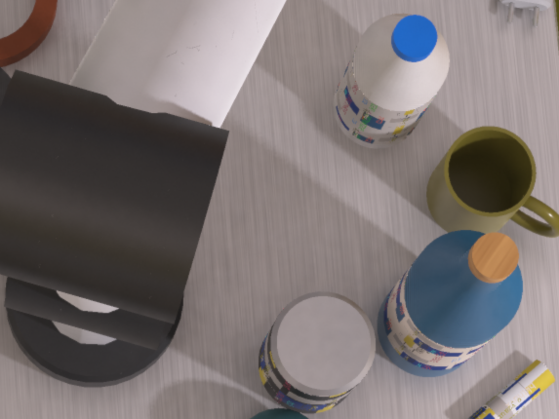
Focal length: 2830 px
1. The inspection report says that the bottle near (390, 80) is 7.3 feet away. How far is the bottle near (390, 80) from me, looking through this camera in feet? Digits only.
7.3
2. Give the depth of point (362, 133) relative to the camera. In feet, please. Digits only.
7.8
